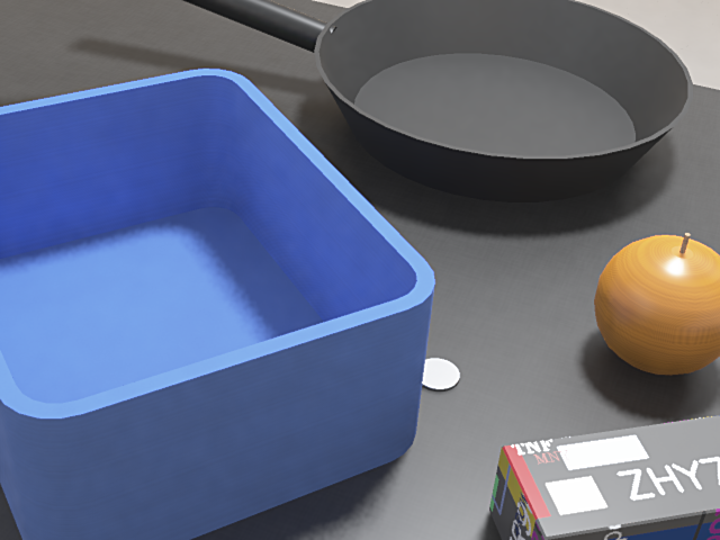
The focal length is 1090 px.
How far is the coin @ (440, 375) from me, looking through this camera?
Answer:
518 millimeters.
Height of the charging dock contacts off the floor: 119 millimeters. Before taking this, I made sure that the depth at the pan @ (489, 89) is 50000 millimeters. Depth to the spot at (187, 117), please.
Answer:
577 millimeters.
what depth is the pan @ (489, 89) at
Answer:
About 749 millimeters, going by the photo. Is 50000 millimeters a typo?
